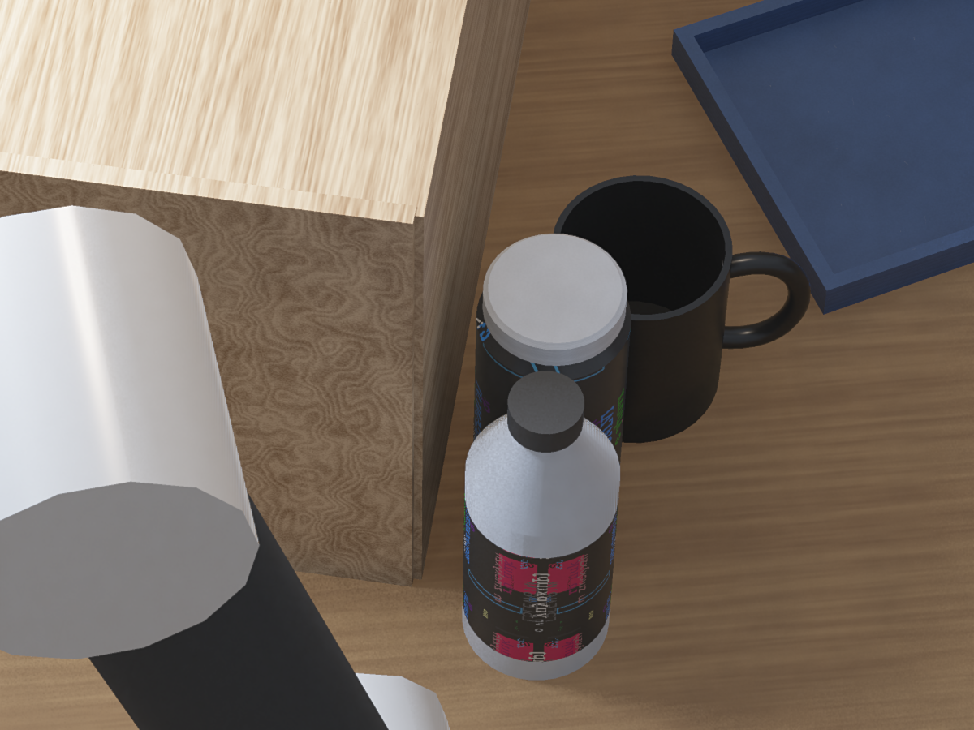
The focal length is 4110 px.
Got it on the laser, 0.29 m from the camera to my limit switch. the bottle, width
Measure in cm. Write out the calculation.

Distance from the camera ~ 165.6 cm
Edges: (464, 523), (616, 528)
Span in the image = sqrt((616 - 464)**2 + (528 - 523)**2) = 152 px
True span = distance from the camera * span in the image / focal length = 165.6 * 152 / 4110 = 6.1 cm
